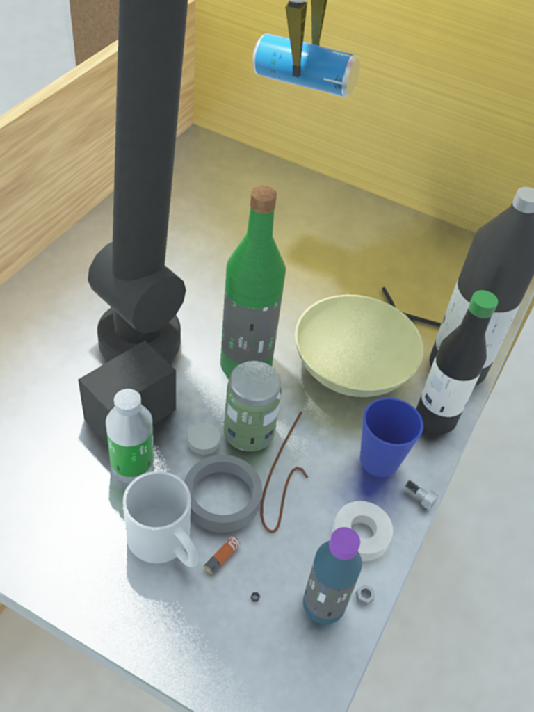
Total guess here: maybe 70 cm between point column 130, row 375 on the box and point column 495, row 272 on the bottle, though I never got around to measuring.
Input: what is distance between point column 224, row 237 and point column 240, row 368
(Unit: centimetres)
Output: Roughly 39.9 cm in a straight line.
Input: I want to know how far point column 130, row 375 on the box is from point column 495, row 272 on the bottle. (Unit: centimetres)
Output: It comes to 47.5 cm.
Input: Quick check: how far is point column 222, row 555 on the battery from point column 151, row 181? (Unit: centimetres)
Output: The distance is about 44.2 cm.
